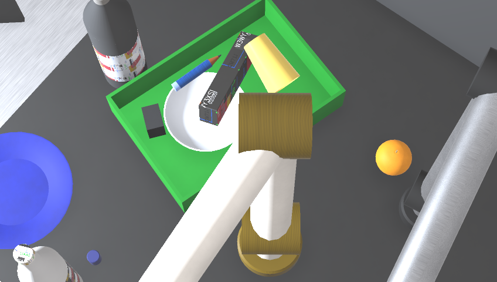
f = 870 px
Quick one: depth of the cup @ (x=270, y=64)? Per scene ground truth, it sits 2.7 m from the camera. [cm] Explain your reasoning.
Distance ≈ 270.0 cm (as stated)
Answer: 270.0 cm
